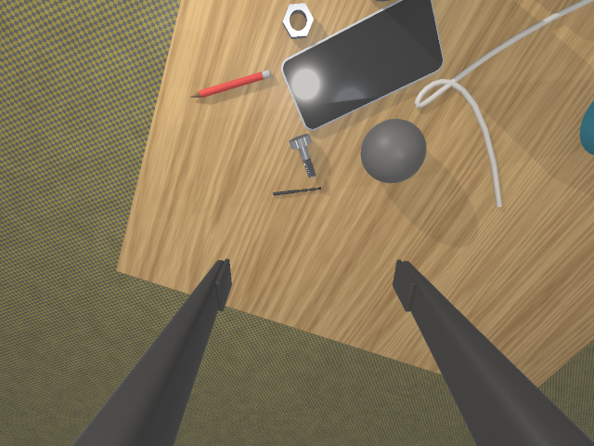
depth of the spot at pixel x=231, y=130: 0.323 meters
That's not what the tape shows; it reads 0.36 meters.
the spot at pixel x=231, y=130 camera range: 0.36 meters
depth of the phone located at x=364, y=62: 0.326 meters
